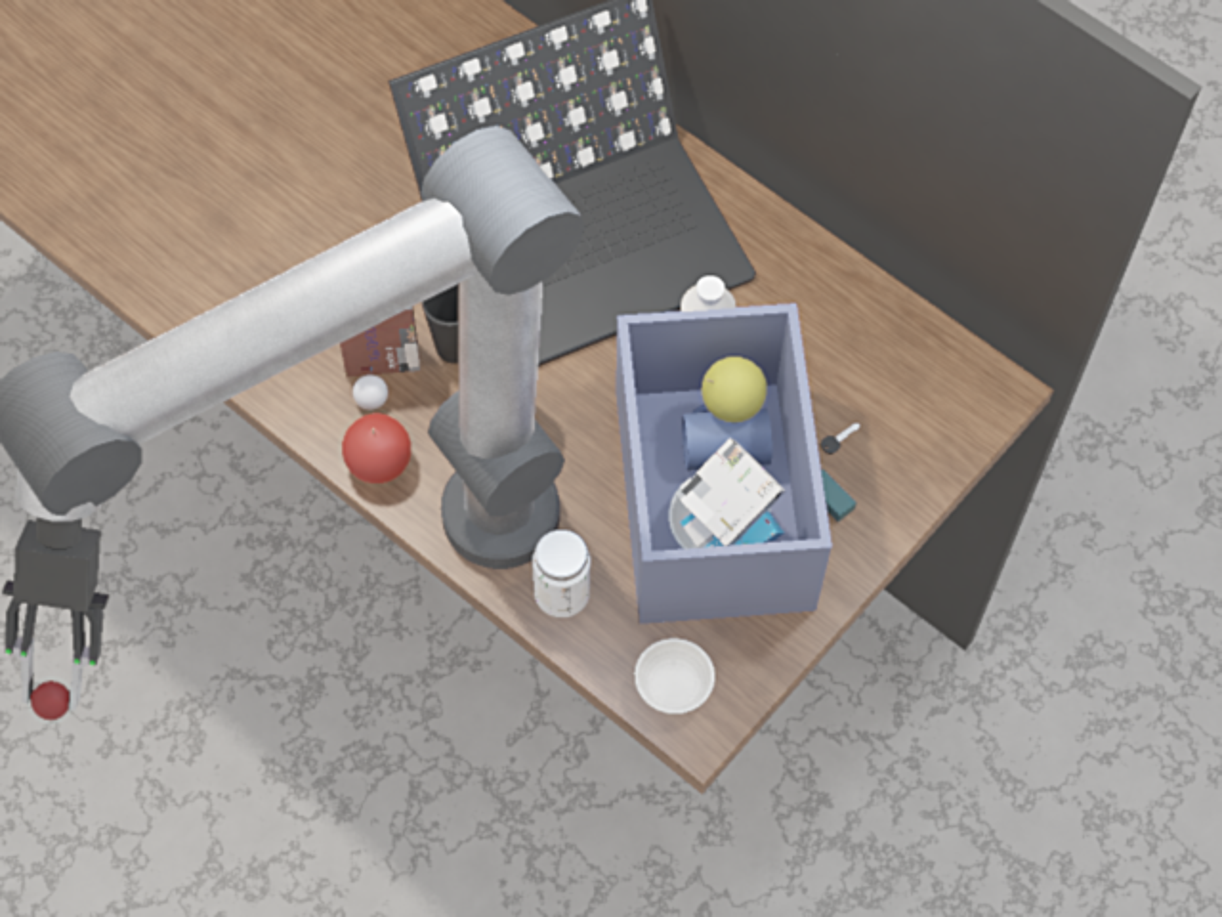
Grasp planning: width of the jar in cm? 6 centimetres
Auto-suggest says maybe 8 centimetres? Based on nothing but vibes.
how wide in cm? 6 centimetres
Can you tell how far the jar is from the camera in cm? 238 centimetres
